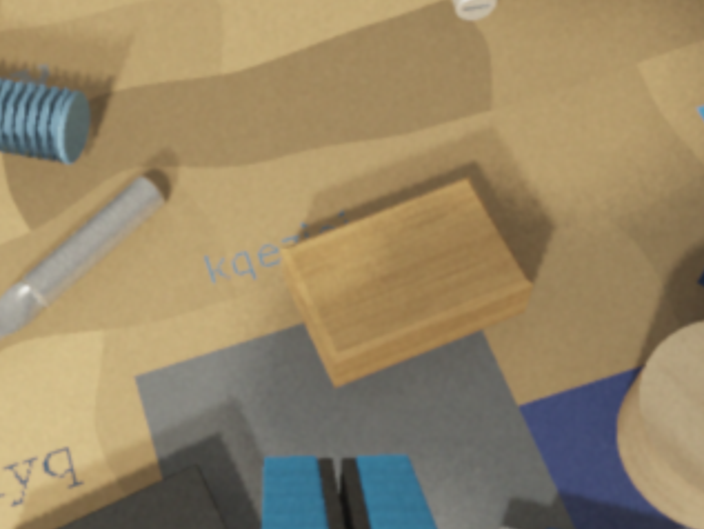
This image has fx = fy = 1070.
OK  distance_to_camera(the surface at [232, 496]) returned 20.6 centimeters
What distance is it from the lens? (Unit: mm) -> 206 mm
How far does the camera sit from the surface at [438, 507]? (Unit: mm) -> around 206 mm
